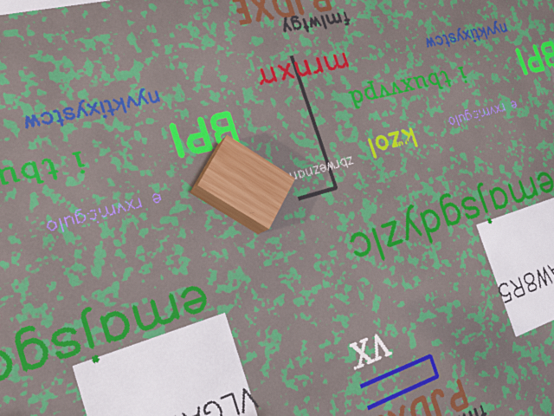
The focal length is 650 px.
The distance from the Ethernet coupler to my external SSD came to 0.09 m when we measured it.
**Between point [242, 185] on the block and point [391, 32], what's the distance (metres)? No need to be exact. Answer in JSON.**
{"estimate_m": 0.11}

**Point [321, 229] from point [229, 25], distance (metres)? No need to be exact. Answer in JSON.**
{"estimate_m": 0.09}

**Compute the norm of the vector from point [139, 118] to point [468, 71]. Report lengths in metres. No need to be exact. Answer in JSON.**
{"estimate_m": 0.16}

